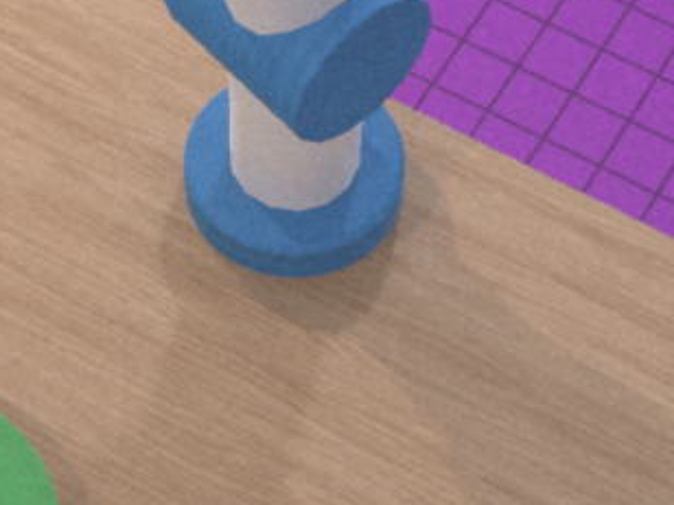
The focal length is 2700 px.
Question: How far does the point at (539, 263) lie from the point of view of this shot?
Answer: 1.6 meters

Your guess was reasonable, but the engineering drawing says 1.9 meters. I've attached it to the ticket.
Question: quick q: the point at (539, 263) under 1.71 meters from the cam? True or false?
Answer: false

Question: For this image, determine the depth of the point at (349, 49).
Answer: 1.68 meters

